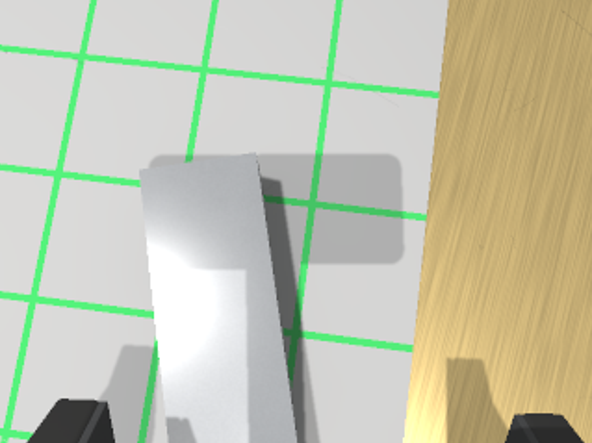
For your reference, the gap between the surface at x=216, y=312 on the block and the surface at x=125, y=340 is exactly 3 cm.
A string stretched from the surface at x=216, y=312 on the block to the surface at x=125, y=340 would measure 3 cm.
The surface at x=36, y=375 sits 12 cm from the camera.
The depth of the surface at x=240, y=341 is 11 cm.
